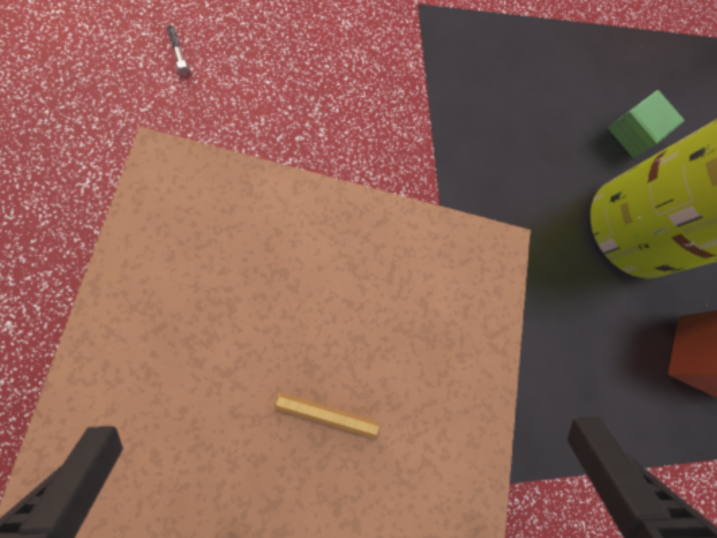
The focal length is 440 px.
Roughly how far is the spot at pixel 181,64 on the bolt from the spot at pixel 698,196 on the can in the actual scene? They're about 30 centimeters apart.
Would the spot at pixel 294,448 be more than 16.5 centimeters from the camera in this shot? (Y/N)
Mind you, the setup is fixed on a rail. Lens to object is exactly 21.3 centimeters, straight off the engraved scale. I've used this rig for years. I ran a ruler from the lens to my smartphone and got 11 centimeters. Y
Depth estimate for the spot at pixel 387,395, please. The depth is 22.9 centimeters.
